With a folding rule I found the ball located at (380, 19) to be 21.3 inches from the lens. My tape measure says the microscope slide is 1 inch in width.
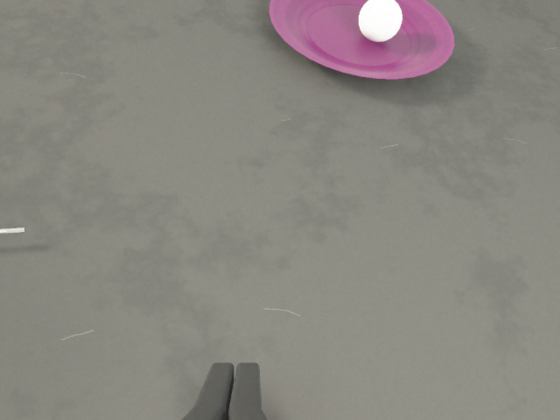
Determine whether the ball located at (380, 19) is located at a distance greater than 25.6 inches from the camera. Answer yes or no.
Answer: no
